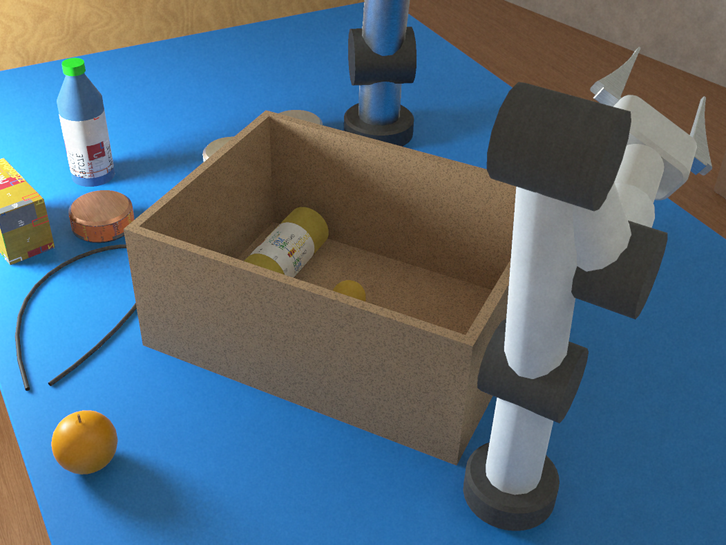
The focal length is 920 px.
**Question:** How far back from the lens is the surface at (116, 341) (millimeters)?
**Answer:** 1102 mm

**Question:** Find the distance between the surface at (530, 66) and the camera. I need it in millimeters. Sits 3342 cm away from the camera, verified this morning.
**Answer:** It looks closer to 3342 mm, so I'd double-check that 3342 cm.

